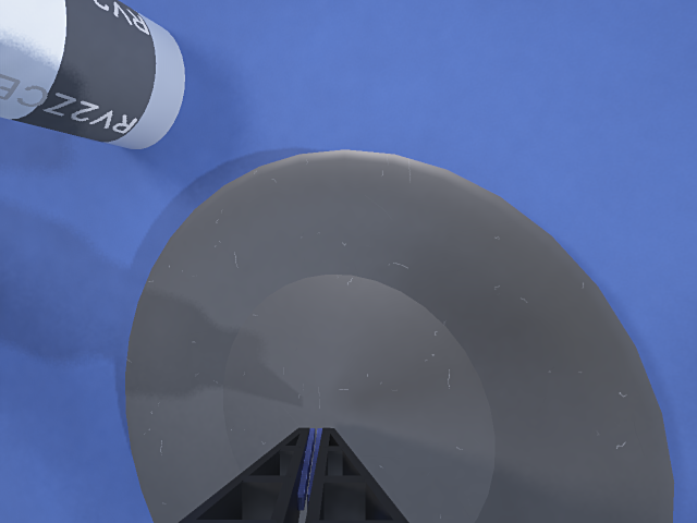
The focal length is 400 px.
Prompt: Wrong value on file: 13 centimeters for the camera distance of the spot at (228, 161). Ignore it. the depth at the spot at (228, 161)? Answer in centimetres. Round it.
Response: 16 centimeters

